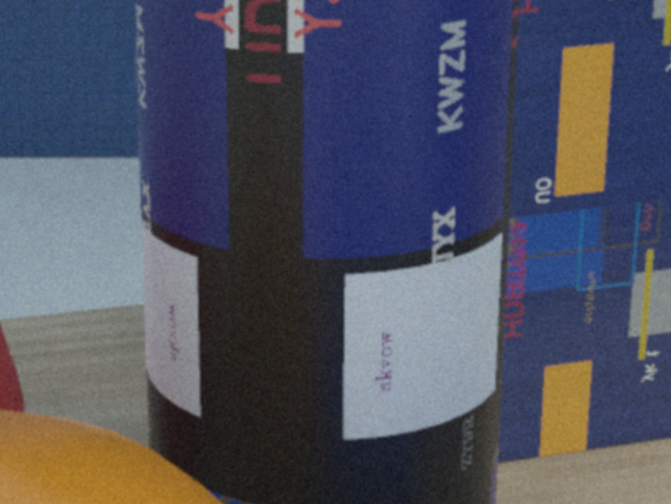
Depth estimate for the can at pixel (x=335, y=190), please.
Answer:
~216 millimeters.
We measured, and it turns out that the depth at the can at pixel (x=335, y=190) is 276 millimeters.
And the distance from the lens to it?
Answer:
276 millimeters.
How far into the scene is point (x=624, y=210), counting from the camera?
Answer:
~407 millimeters.
